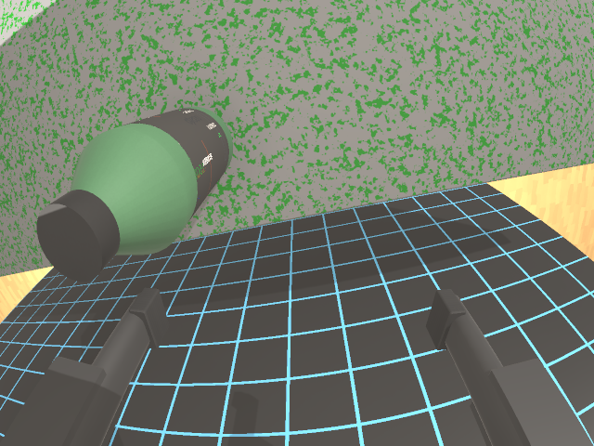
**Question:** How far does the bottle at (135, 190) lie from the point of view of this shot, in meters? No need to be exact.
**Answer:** I'd estimate 0.1 metres.

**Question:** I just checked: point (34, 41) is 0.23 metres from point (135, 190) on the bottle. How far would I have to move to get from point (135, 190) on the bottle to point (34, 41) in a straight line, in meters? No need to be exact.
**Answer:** The answer is 0.23 metres.

